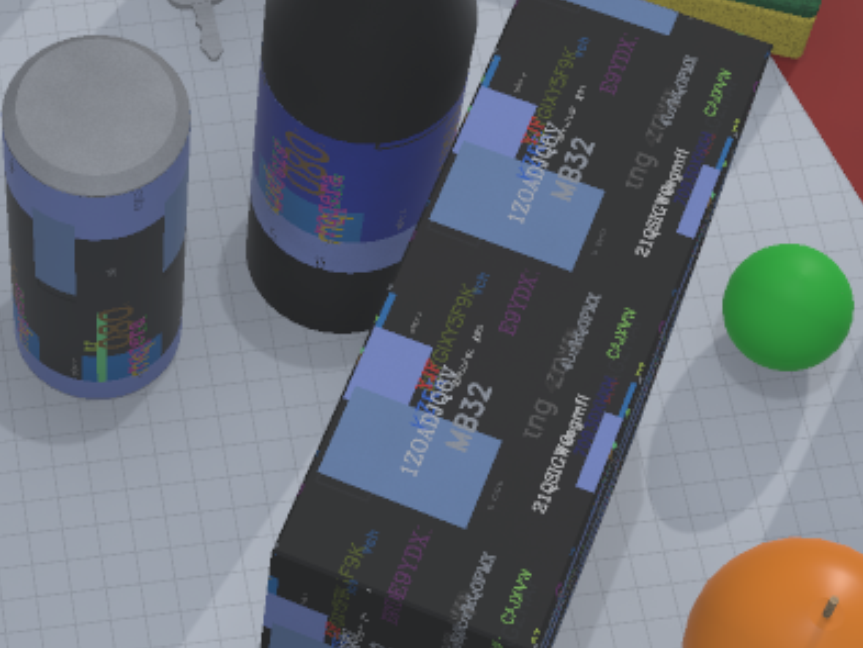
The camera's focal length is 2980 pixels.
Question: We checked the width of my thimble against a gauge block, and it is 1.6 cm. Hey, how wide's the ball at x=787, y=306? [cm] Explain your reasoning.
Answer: Depth ≈ 91.4 cm
Opposite edges: (743, 352), (833, 262)
Size in pixels = √((833 - 743)² + (352 - 262)²) = 127 px
Physical size = depth · size in pixels / focal length = 91.4 · 127 / 2980 = 3.9 cm
